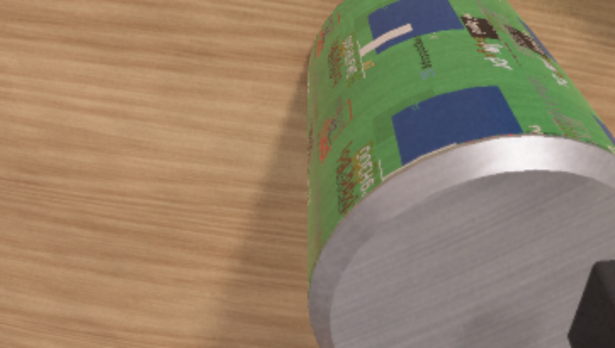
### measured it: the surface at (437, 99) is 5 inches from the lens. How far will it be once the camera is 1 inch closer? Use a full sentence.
It works out to 4 inches.

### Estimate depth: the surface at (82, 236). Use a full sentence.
The camera is separated from the surface at (82, 236) by 10.2 inches.

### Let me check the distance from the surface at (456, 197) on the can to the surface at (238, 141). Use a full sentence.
The Euclidean distance from the surface at (456, 197) on the can to the surface at (238, 141) measures 5.2 inches.

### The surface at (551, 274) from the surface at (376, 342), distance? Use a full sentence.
The segment joining the surface at (551, 274) and the surface at (376, 342) has a length of 1.4 inches.

